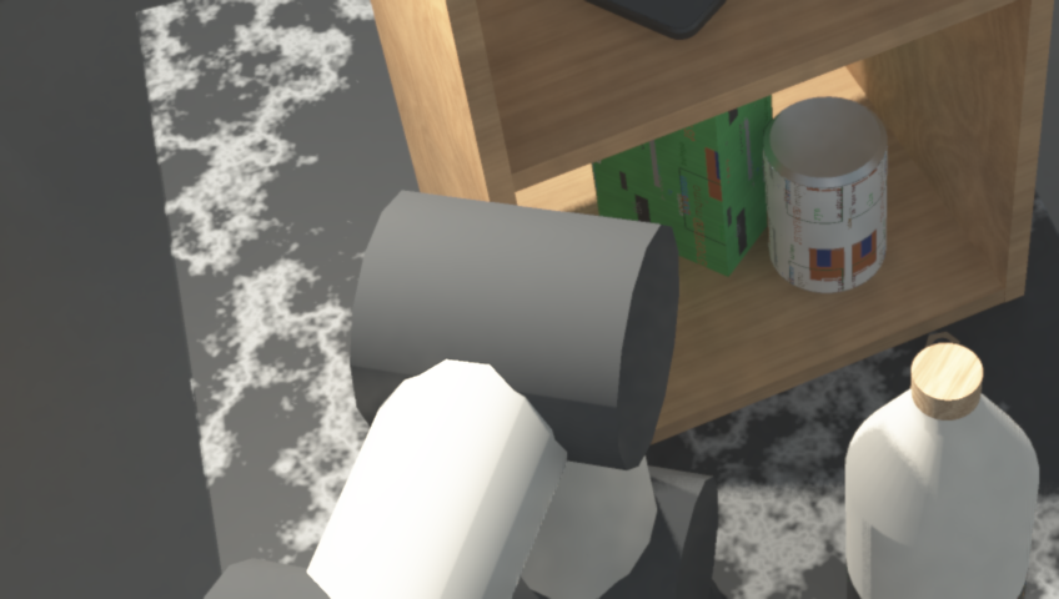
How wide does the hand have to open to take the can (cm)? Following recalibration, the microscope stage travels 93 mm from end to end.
Approx. 7.2 cm.
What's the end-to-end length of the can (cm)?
Approx. 12.5 cm.
